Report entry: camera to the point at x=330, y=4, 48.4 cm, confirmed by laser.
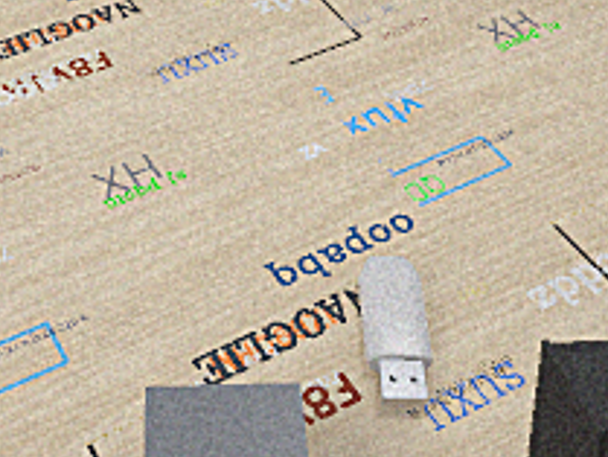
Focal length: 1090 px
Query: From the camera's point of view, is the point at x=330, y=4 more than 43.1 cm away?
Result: yes
